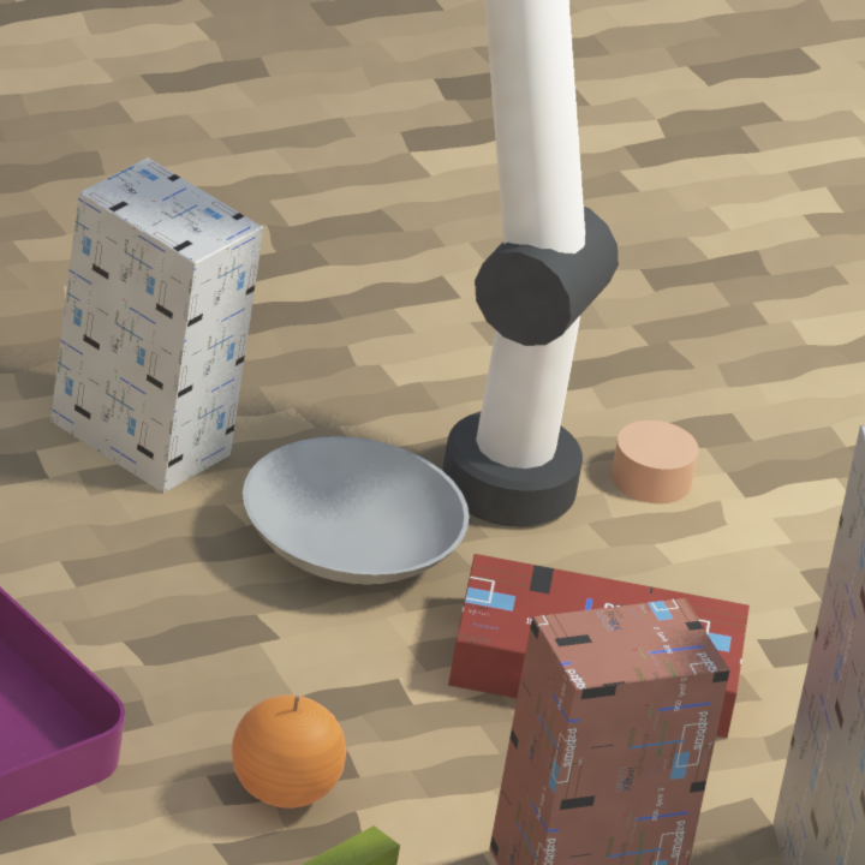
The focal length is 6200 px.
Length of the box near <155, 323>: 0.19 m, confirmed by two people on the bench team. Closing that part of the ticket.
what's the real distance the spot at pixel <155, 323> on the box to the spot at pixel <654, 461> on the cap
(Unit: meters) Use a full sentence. In the real scene, the spot at pixel <155, 323> on the box and the spot at pixel <654, 461> on the cap are separated by 0.34 m, point to point.
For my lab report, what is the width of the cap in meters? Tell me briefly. Edge to edge, the cap spans 0.05 m.
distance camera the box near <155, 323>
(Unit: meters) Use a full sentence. Measured from the camera, the box near <155, 323> is 3.78 m away.
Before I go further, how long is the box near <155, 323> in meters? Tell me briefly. Along its longest axis, the box near <155, 323> measures 0.19 m.
